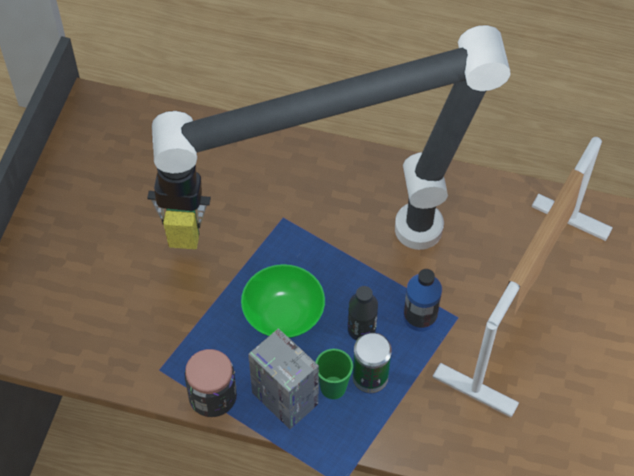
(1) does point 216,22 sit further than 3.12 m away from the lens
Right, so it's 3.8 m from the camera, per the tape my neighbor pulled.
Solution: yep
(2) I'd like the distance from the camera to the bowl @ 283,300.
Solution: 2.45 m
